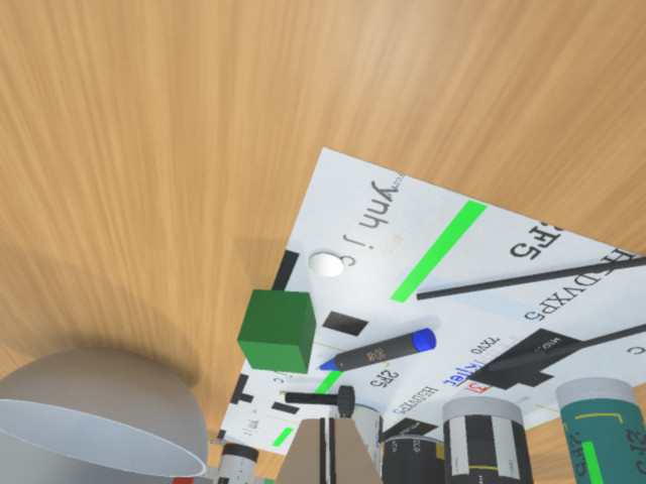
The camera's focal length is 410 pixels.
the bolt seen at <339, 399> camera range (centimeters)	34
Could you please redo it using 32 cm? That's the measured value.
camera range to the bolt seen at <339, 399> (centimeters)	32
